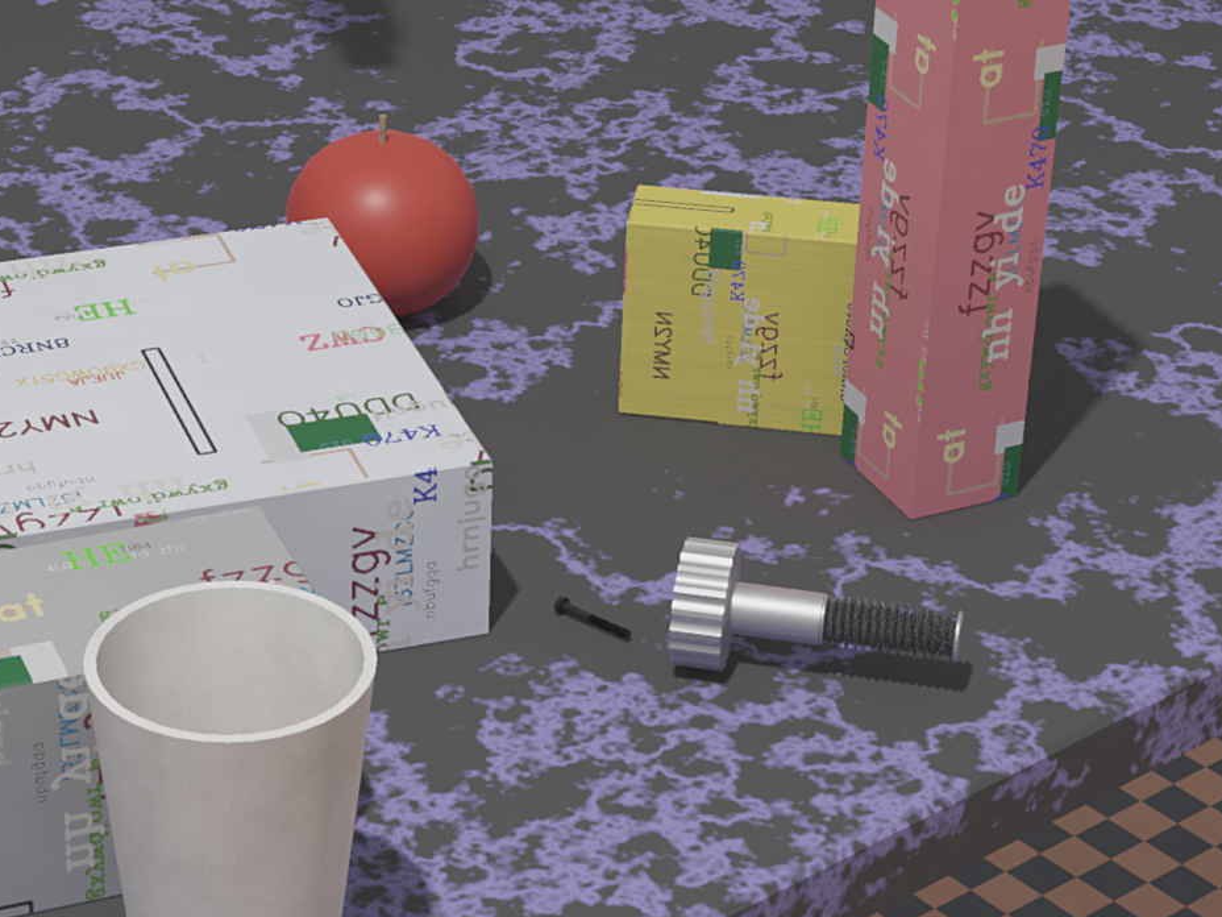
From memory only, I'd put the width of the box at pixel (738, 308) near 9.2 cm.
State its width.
7.4 cm

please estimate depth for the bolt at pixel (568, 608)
114.9 cm

